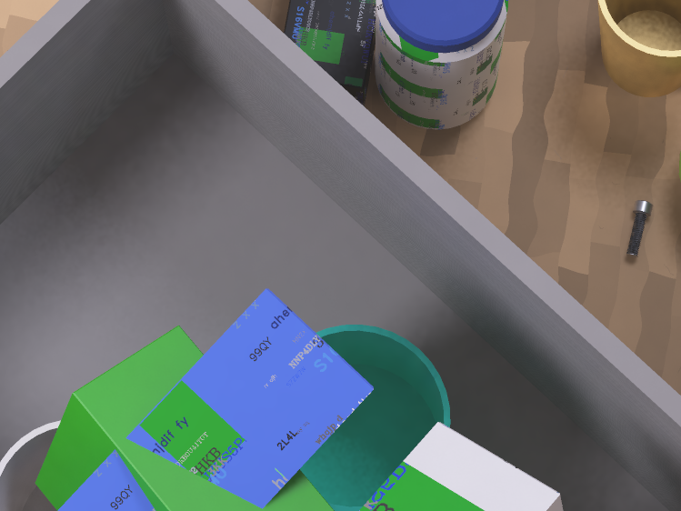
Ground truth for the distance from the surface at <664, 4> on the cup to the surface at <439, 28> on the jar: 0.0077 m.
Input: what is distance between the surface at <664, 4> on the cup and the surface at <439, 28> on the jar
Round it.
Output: Roughly 0.2 m. The 0.0077 m figure must have the wrong number or unit.
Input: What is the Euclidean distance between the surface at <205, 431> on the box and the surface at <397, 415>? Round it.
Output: 0.2 m
